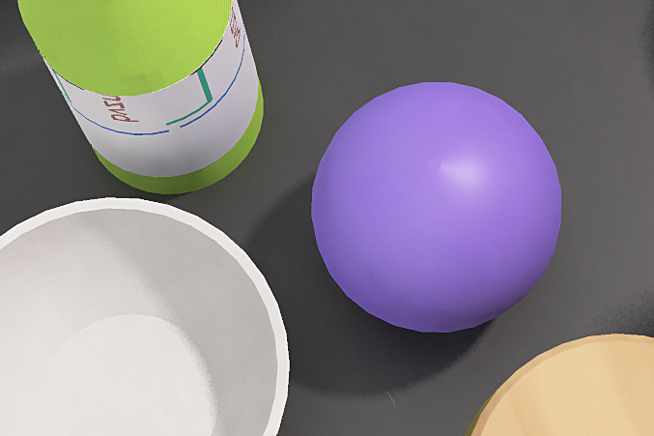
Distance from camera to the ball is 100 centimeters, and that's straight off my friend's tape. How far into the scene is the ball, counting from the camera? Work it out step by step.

Distance from the camera ≈ 100.0 cm (from the question)
Answer: 100.0 cm
